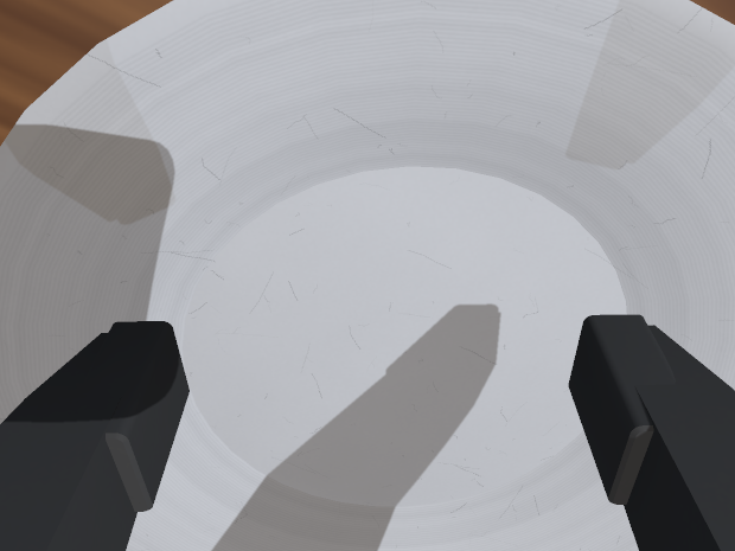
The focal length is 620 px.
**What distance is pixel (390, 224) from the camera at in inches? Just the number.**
4.5

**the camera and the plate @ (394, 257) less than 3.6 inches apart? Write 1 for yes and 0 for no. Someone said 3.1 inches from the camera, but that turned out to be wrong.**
0.

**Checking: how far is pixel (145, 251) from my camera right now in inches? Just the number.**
4.3

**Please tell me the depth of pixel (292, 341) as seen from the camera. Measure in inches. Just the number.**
5

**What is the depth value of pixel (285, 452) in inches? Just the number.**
5.8

